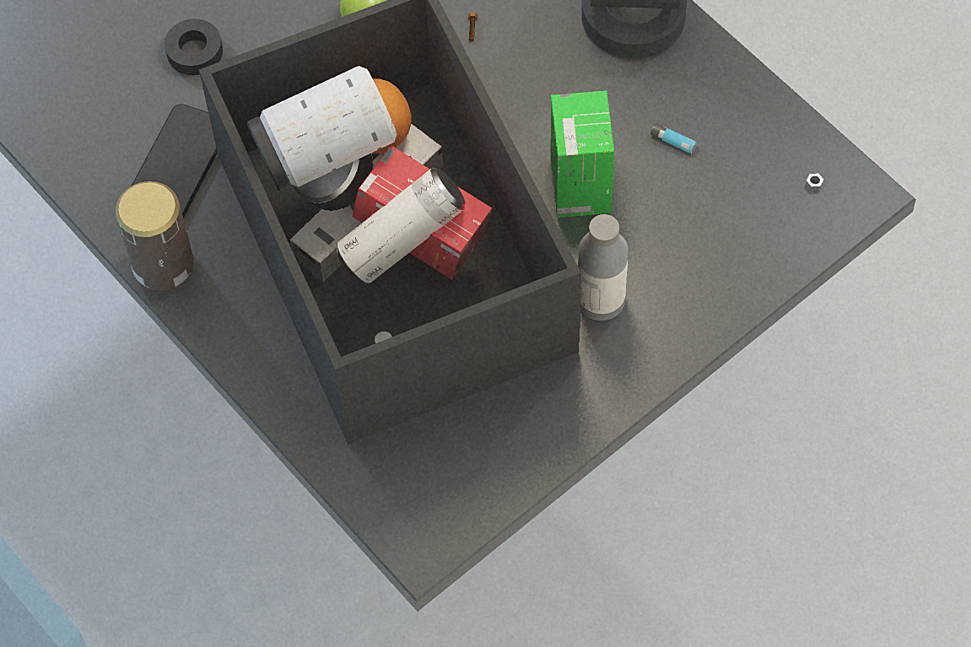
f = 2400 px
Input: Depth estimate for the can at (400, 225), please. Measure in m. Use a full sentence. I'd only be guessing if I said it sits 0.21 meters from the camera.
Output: Seen from the camera, the can at (400, 225) lies at a depth of 2.42 meters.
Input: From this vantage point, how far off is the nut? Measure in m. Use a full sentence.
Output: Relative to the camera, the nut sits at a depth of 2.58 meters.
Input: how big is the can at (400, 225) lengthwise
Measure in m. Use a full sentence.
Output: The overall length of the can at (400, 225) works out to 0.14 meters.
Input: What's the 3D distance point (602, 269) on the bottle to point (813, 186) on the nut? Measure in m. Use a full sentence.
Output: Measured point to point, point (602, 269) on the bottle and point (813, 186) on the nut are 0.3 meters apart.
